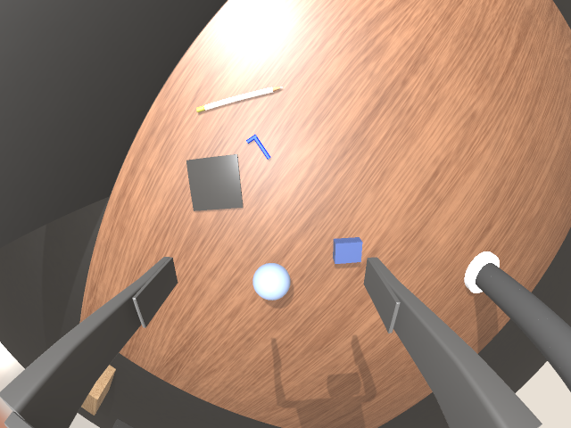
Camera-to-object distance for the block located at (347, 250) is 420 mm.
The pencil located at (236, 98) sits 360 mm from the camera.
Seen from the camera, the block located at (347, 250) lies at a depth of 420 mm.
